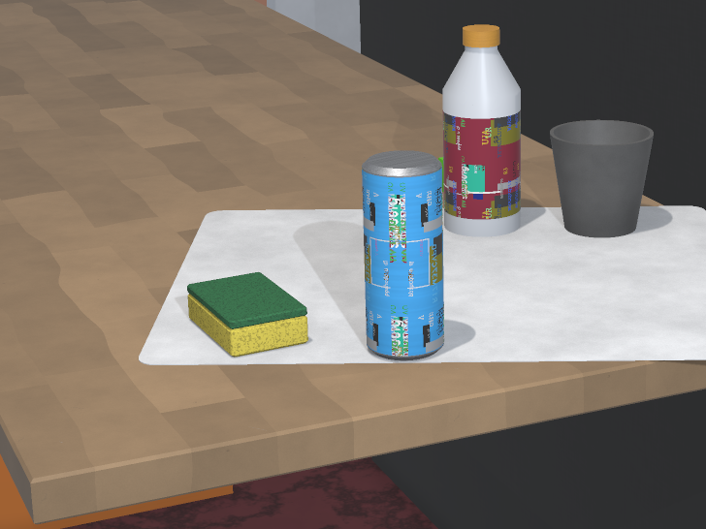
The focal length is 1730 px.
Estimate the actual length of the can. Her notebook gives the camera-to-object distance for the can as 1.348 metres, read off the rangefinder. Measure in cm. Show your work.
Distance = 134.8 cm, as given
Edges: (401, 150), (405, 359)
Apparent size = √((405 - 401)² + (359 - 150)²) = 209 px
Physical size = distance · apparent size / focal length = 134.8 · 209 / 1730 = 16.3 cm
